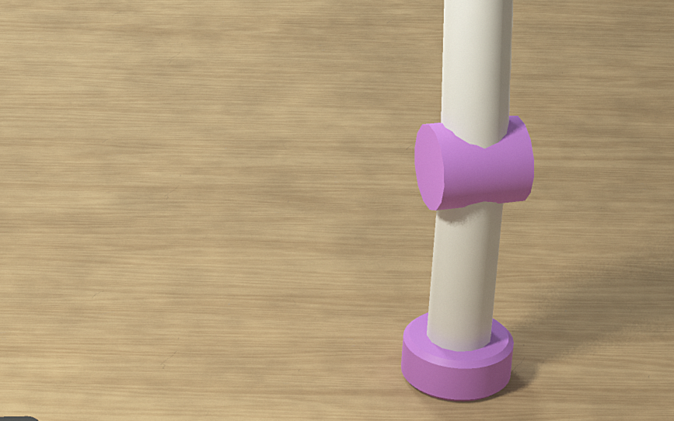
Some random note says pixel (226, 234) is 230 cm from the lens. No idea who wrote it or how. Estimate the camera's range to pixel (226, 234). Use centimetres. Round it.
210

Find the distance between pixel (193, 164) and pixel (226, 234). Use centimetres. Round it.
12

